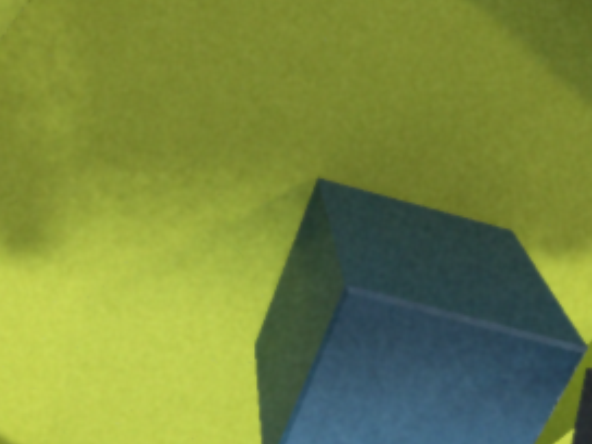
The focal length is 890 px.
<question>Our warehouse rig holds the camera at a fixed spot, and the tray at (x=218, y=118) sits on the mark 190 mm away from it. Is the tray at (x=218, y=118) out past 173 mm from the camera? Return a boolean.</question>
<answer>true</answer>
